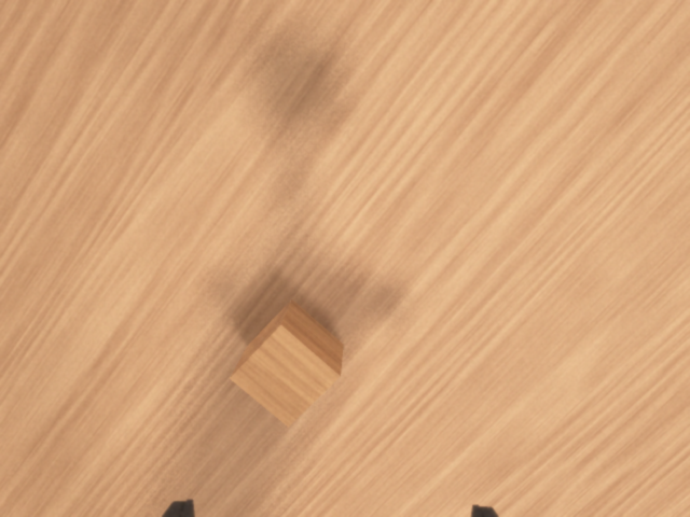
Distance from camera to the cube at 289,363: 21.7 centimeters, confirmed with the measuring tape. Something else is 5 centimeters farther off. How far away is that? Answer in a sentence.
Going by the figure you gave, it's 26.7 centimeters.
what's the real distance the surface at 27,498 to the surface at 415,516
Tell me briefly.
21.2 centimeters
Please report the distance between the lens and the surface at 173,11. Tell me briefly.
Depth: 21.7 centimeters.
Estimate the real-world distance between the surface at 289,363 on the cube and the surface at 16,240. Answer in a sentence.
It comes to 14.6 centimeters.
